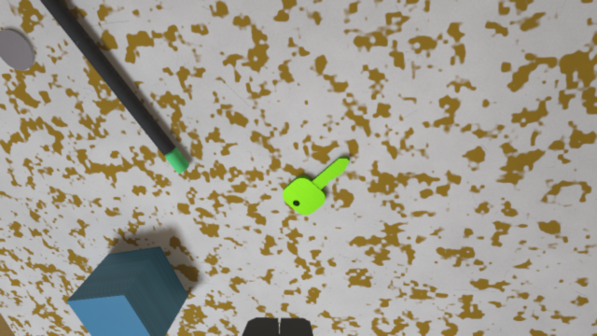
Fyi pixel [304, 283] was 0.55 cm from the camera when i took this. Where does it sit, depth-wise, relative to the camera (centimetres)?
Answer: It looks closer to 27.4 cm, so I'd double-check that 0.55 cm.
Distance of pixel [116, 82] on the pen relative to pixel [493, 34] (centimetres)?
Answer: About 17.7 cm.
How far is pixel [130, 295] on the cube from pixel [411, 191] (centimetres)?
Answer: About 16.7 cm.
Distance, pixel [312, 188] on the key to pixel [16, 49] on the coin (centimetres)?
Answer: About 17.1 cm.
